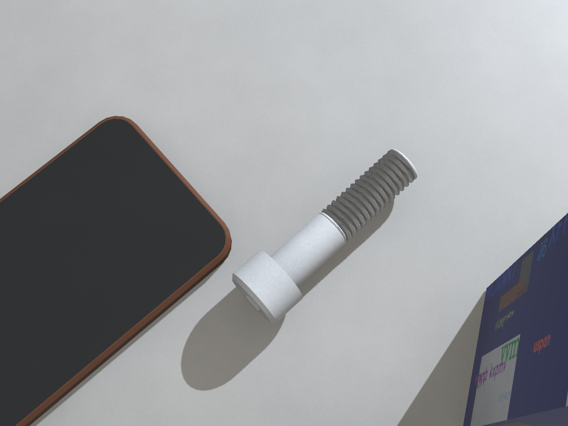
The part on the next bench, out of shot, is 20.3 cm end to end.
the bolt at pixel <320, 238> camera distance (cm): 32.1
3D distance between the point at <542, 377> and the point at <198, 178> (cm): 17.2
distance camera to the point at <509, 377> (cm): 26.2
